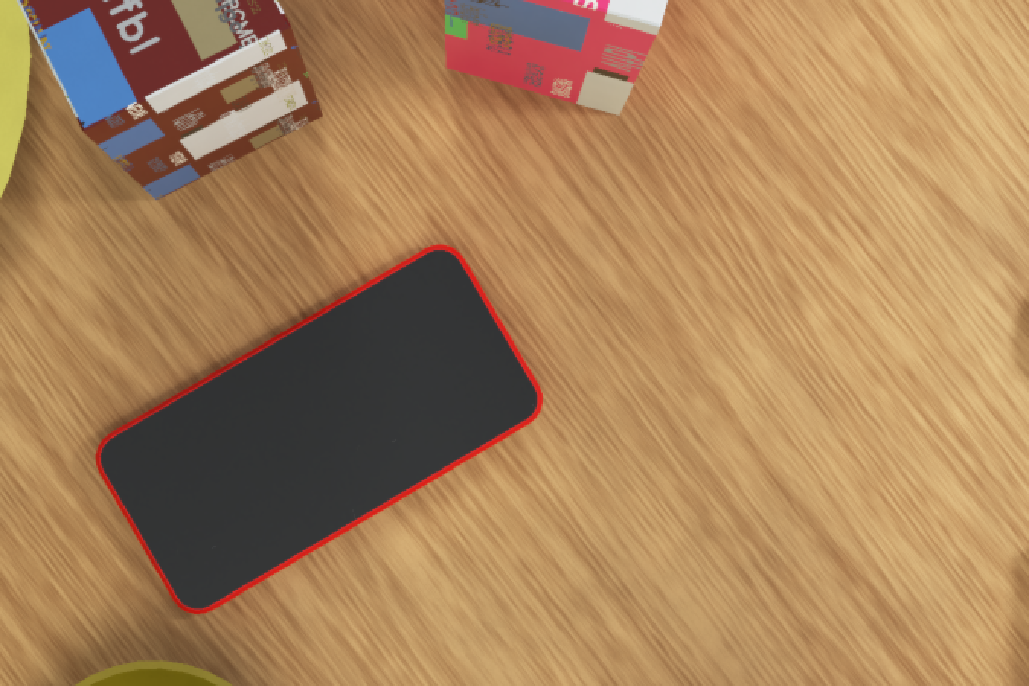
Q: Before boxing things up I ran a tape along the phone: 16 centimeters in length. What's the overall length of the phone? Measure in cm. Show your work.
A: Physical span ≈ 16.0 cm, as given
So the length is 16.0 cm.
